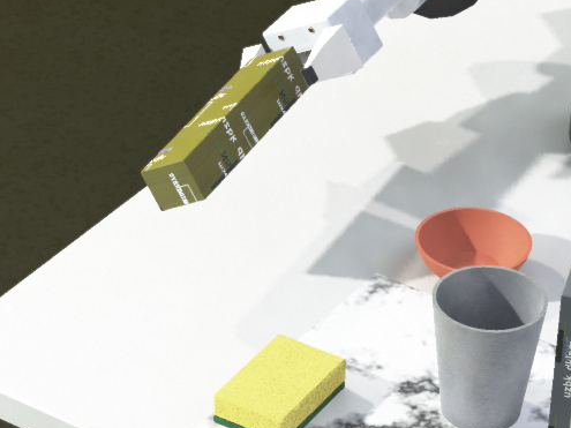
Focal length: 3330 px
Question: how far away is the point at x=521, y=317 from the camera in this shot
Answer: 2.48 m

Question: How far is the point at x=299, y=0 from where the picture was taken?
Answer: 4.74 m

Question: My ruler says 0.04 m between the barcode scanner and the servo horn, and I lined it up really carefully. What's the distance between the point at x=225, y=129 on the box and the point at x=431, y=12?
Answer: 0.3 m

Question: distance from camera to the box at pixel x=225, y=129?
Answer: 2.6 m

